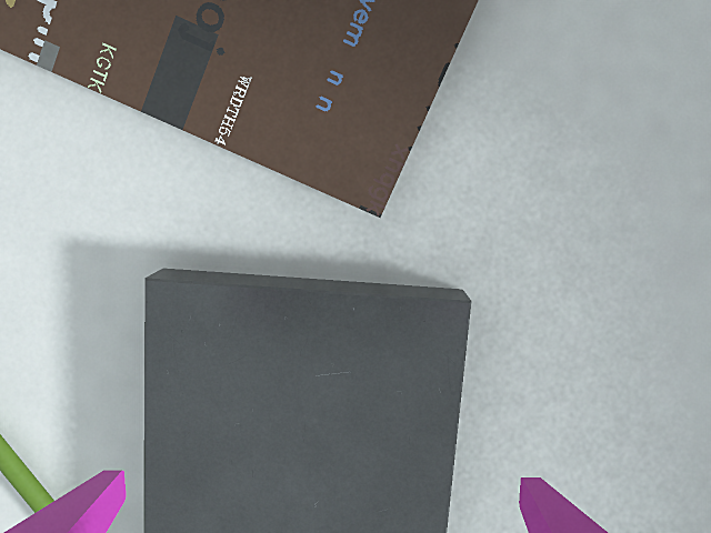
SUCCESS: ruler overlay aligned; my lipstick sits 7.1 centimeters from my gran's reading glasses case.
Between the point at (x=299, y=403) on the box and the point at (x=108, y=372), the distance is 8.4 centimeters.
